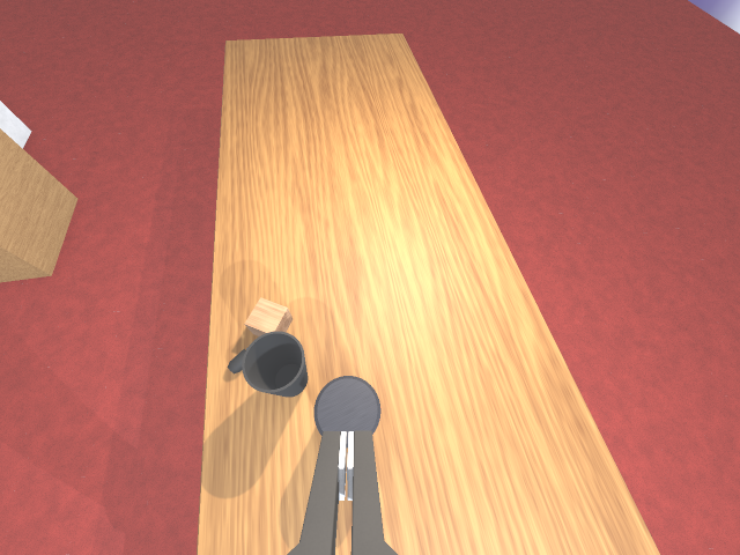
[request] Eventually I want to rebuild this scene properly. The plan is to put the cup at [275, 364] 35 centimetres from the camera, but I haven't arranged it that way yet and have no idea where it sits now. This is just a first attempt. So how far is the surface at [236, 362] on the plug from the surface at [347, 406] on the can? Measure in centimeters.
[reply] 19.8cm
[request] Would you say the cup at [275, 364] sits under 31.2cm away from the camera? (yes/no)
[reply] no
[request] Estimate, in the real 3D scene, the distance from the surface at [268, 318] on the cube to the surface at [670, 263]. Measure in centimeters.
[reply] 219cm
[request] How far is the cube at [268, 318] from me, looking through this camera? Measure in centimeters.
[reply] 45cm
